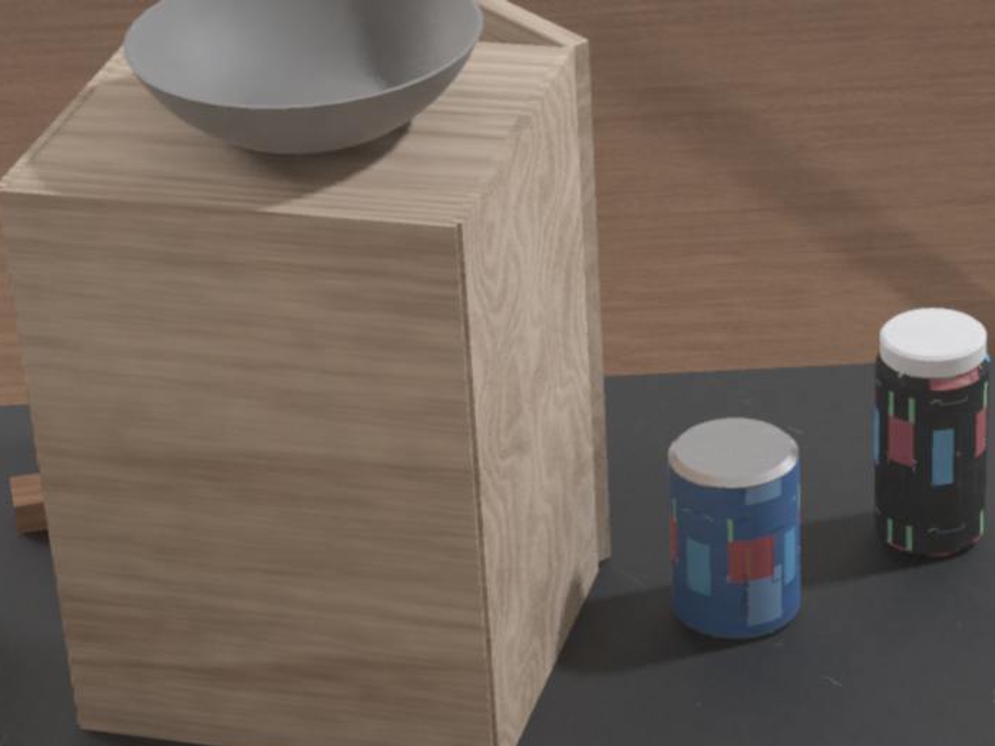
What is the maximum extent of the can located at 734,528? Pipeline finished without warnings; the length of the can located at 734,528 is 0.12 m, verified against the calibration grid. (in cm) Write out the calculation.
True span = 12.0 cm (as stated)
So the length is 12.0 cm.
